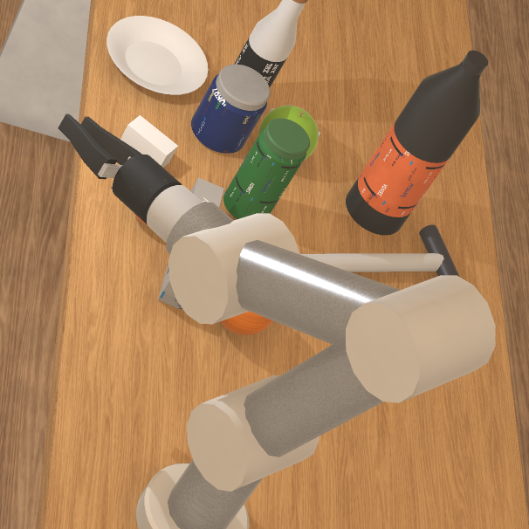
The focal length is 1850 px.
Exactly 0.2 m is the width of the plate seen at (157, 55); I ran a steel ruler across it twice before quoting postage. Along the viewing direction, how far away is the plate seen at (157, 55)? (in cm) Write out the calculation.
Physical size = 20.0 cm, as given
Endpoints: (109, 31), (205, 79)
Apparent size = sqrt((205 - 109)^2 + (79 - 31)^2) = 107 px
Depth = focal length * physical size / apparent size = 1850 * 20.0 / 107 = 345.8 cm
